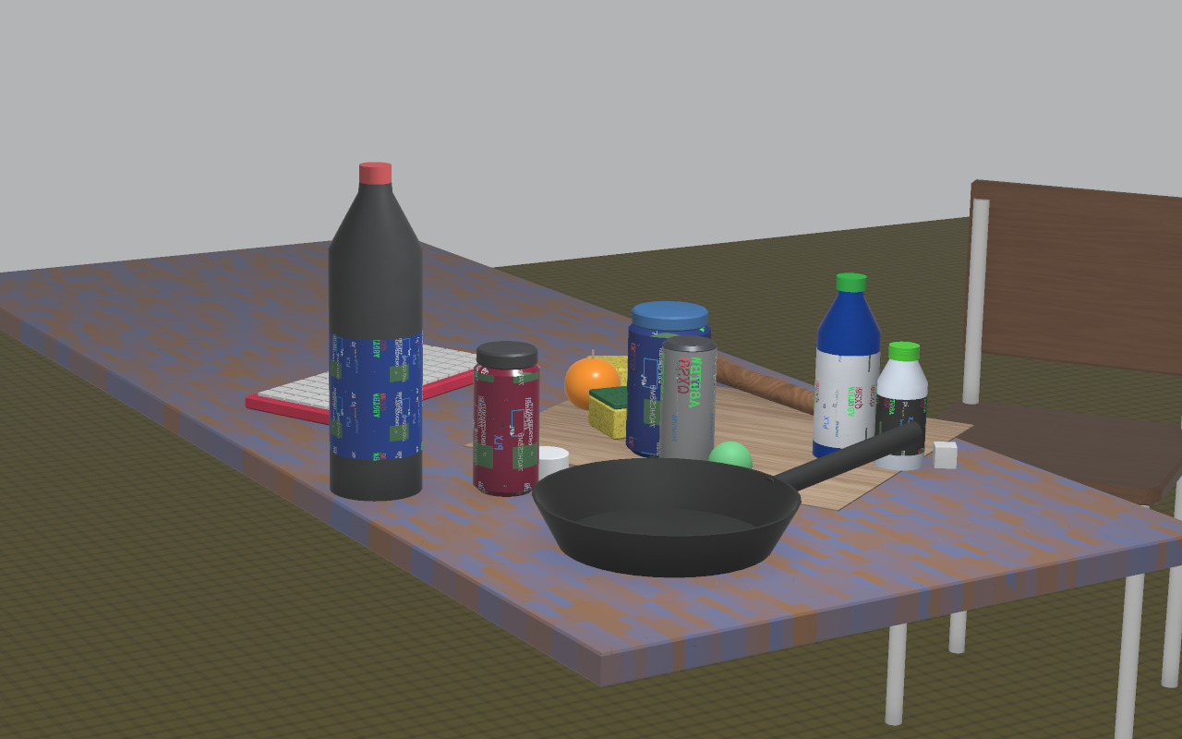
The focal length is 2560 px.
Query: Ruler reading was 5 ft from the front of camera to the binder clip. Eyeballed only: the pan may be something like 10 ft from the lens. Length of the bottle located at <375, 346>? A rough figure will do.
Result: About 1 ft
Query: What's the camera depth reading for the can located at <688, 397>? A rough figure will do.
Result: About 8 ft
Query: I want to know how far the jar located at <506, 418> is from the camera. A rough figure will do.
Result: About 8 ft
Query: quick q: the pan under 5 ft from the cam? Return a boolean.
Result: False
